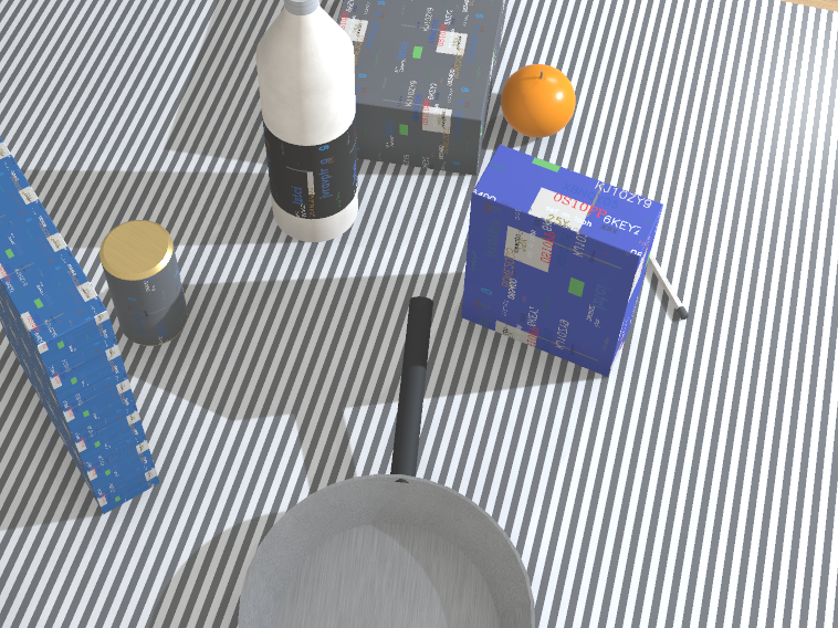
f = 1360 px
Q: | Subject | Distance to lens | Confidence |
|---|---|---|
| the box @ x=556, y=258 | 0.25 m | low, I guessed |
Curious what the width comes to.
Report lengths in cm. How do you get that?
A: Depth ≈ 118.5 cm
Endpoints: (469, 229), (639, 292)
Span in the image = √((639 − 469)² + (292 − 229)²) = 181 px
True span = depth × span in the image / focal length = 118.5 × 181 / 1360 = 15.8 cm
